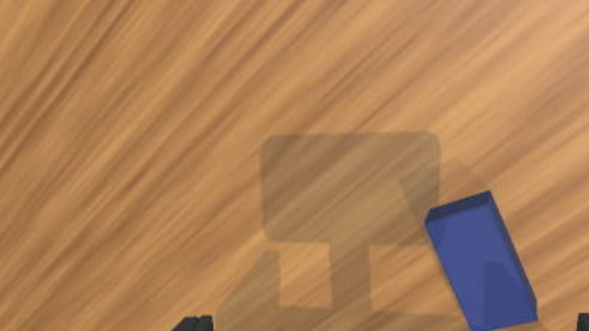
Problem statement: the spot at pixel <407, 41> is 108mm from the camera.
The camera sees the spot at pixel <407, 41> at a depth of 108mm.
